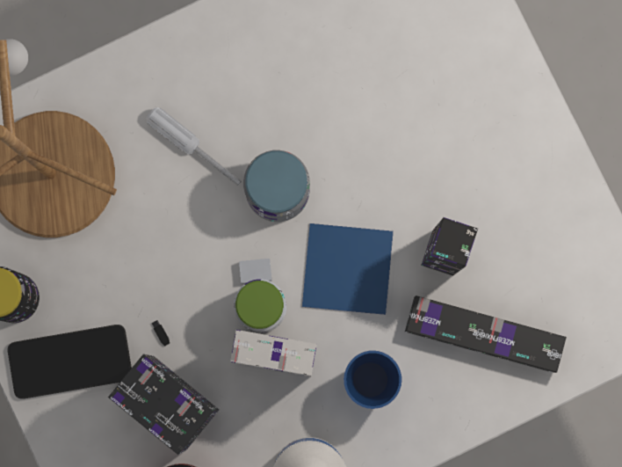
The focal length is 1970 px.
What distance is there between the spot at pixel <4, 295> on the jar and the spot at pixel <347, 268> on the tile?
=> 0.42 m.
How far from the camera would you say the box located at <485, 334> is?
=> 2.37 m.
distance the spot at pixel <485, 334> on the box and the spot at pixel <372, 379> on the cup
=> 0.15 m.
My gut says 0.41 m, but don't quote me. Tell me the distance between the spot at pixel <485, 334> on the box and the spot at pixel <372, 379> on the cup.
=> 0.15 m.
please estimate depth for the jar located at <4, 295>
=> 2.26 m.
